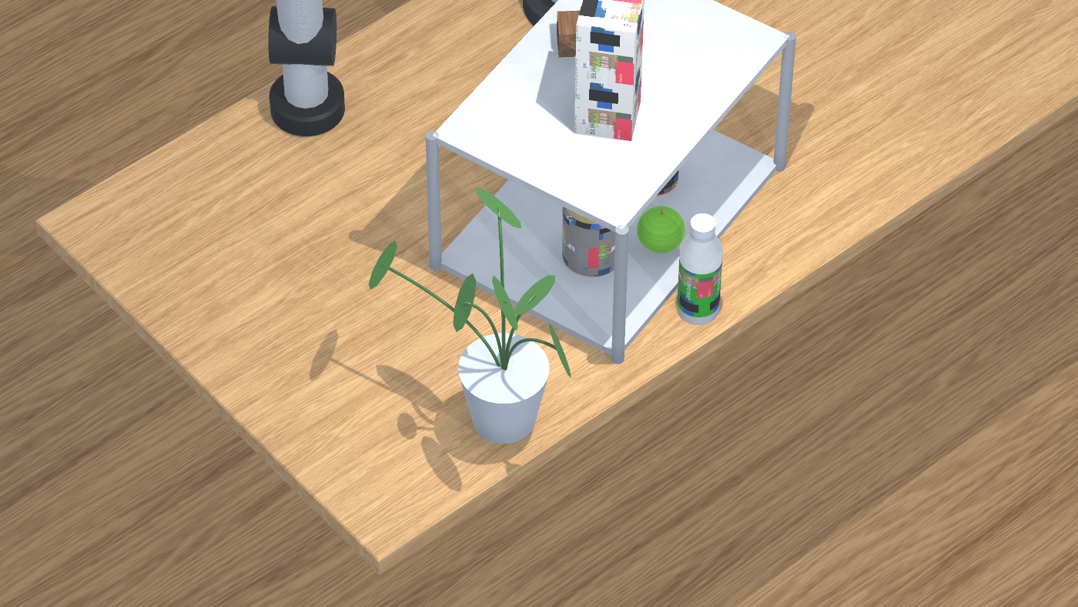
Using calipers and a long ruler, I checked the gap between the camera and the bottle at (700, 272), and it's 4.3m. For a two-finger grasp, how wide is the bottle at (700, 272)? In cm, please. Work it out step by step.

Depth ≈ 430.0 cm, as given
Endpoints: (679, 268), (721, 270)
Apparent size = √((721 - 679)² + (270 - 268)²) = 42 px
Focal length ≈ 3570 px
Real size = depth · apparent size / focal length = 430.0 · 42 / 3570 = 5.1 cm
